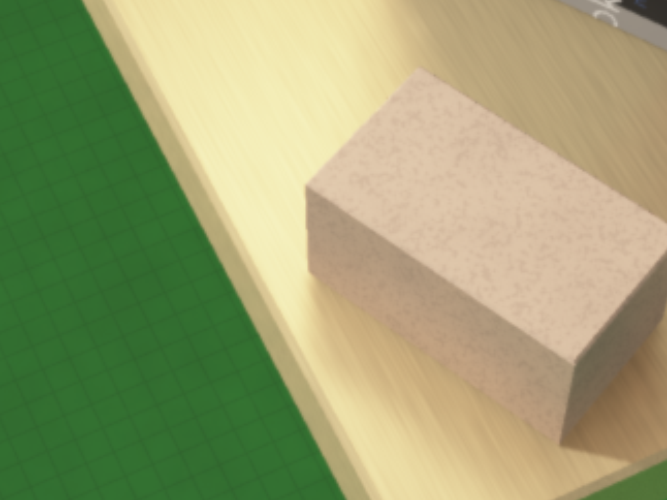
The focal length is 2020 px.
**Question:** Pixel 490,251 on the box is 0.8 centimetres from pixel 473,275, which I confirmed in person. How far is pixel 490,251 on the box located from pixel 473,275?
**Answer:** 0.8 centimetres.

